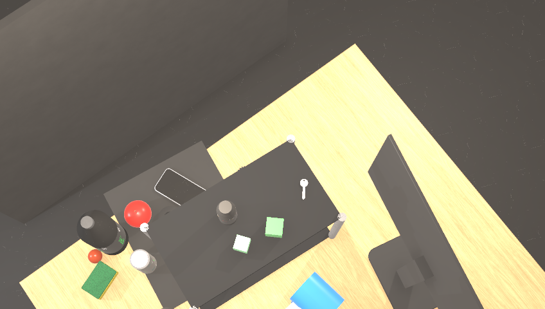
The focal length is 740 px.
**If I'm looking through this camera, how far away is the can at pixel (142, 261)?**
It's about 1.95 m away.

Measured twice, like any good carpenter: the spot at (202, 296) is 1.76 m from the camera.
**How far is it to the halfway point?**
That would be 0.88 m.

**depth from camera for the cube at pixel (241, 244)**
That's 1.76 m.

